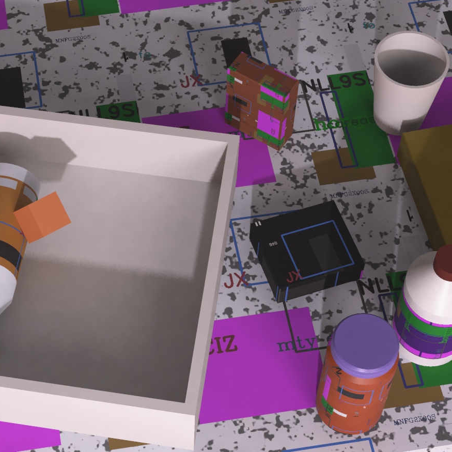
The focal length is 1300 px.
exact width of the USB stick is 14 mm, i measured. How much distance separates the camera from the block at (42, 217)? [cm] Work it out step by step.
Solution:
Actual size ≈ 4.5 cm
Edges: (21, 228), (63, 207)
Size in the image = √((63 - 21)² + (228 - 207)²) = 47 px
Distance = focal length · actual size / size in the image = 1300 · 4.5 / 47 = 124.5 cm
